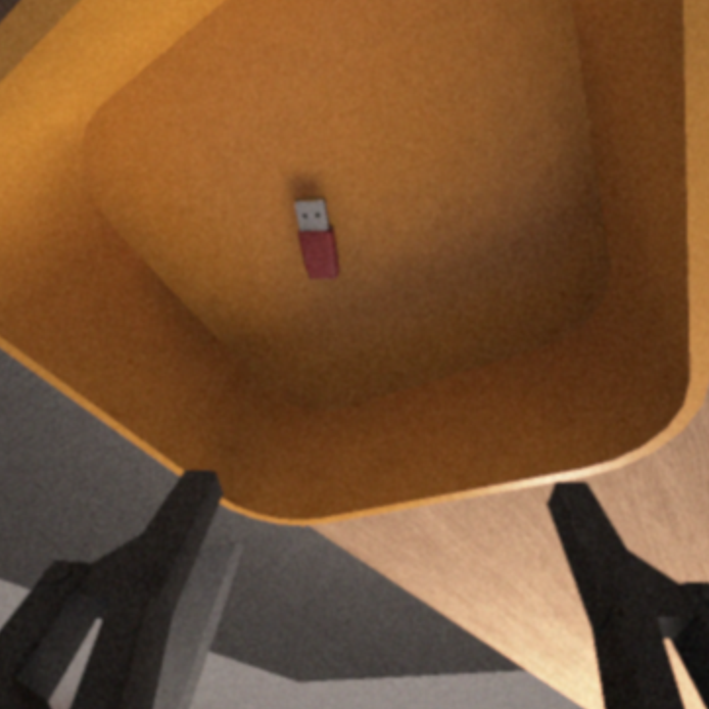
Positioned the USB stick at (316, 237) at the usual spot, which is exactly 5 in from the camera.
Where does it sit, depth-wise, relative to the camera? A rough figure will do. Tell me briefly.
The depth is 5 in.
